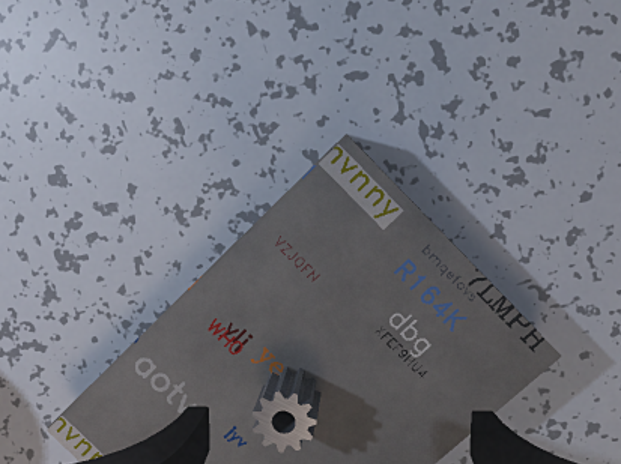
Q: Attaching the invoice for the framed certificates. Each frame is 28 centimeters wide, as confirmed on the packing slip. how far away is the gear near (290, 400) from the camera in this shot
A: Roughly 20.1 centimeters.
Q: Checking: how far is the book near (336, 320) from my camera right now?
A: About 21.4 centimeters.
